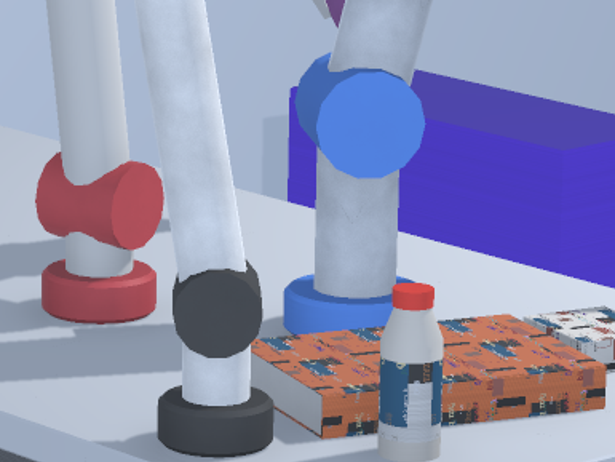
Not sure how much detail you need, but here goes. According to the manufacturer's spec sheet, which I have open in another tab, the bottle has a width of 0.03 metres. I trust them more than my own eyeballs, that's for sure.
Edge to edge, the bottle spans 0.03 metres.
